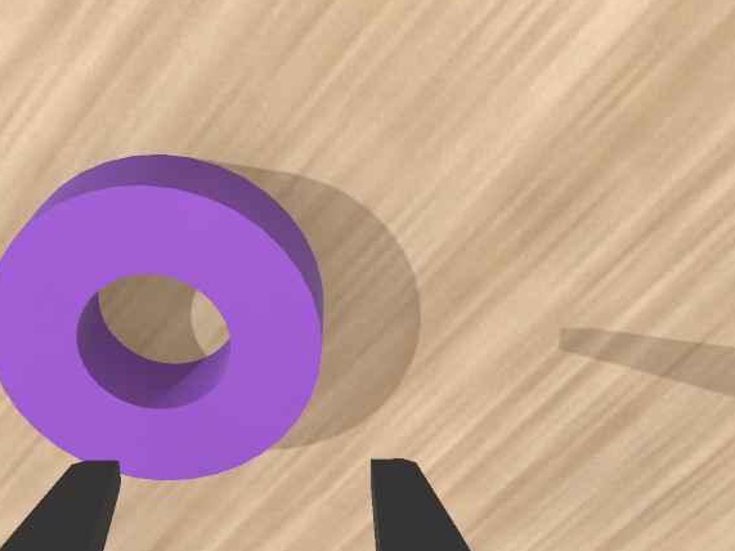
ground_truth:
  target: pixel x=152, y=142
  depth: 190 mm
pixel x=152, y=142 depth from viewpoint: 190 mm
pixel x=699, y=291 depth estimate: 207 mm
